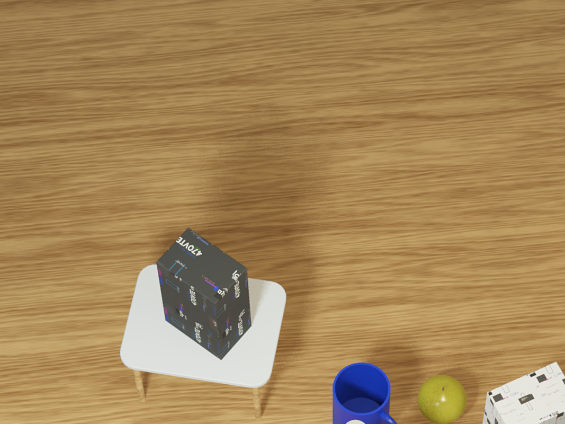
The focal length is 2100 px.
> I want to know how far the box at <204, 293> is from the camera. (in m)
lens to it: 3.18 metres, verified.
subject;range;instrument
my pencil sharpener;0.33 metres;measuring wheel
It's 3.18 metres.
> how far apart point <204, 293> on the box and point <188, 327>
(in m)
0.17 metres
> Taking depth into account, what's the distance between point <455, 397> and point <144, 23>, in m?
Straight line: 0.96 metres.
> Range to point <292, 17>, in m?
It's 3.87 metres away.
